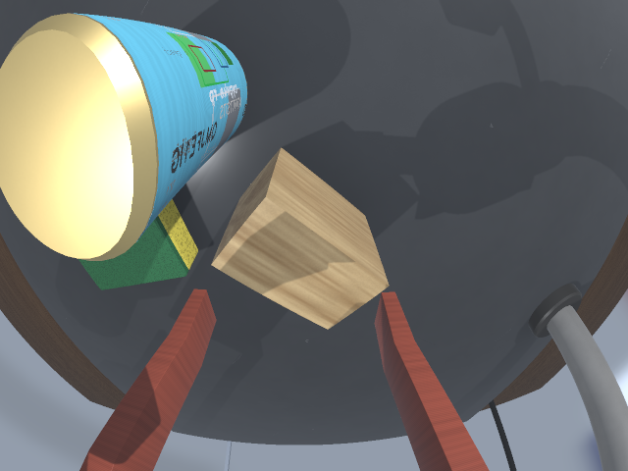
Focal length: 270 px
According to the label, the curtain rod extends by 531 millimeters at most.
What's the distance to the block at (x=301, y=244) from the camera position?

113 millimeters

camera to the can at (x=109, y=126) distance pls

43 millimeters

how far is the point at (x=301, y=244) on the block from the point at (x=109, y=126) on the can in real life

84 millimeters

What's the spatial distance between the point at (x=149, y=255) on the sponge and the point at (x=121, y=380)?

392 millimeters

